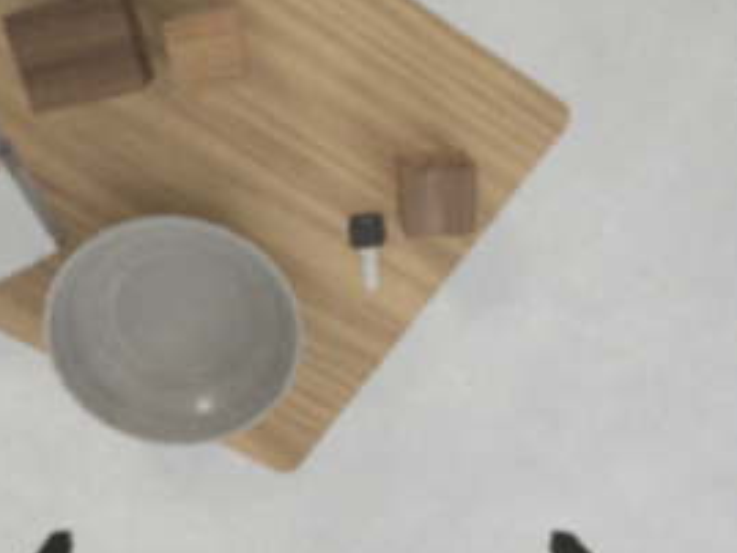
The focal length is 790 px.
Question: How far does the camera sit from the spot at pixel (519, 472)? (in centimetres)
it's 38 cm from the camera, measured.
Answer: 38 cm

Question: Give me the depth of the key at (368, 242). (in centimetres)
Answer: about 32.2 cm

